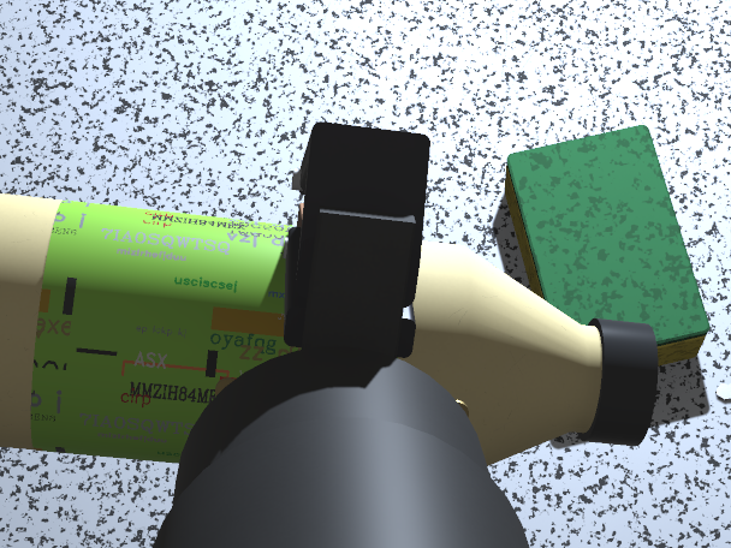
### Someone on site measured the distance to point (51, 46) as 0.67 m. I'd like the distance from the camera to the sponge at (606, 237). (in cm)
59.4

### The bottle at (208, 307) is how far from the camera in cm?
29.5

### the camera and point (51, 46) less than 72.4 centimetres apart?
yes

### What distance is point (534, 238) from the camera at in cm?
59.6

